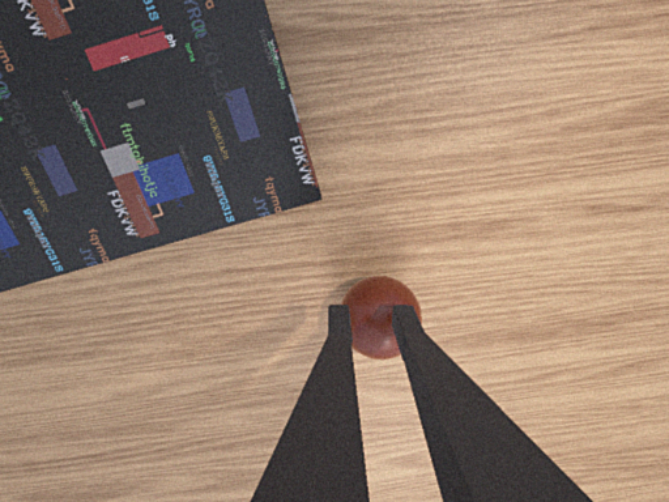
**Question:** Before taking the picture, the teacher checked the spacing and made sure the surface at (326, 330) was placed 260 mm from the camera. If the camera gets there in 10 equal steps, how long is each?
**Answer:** 26 mm

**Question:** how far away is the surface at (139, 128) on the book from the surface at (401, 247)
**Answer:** 166 mm

